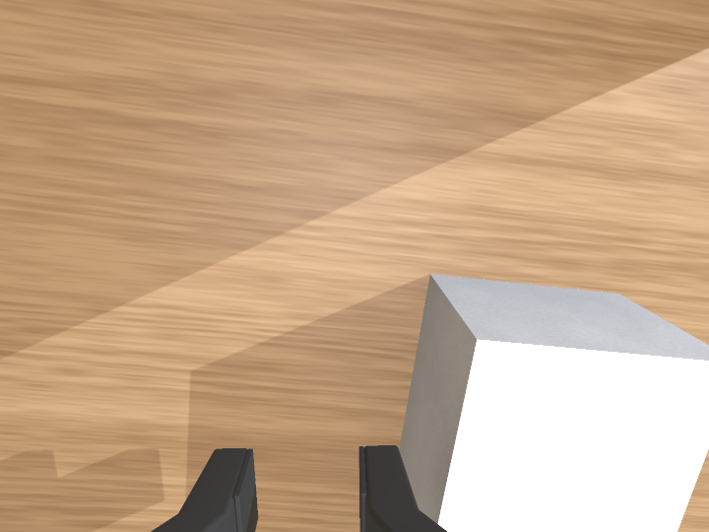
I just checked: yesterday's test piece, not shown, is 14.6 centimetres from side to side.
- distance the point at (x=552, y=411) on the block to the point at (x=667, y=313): 7.4 centimetres
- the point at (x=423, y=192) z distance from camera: 13.9 centimetres
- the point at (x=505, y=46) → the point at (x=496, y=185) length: 3.7 centimetres
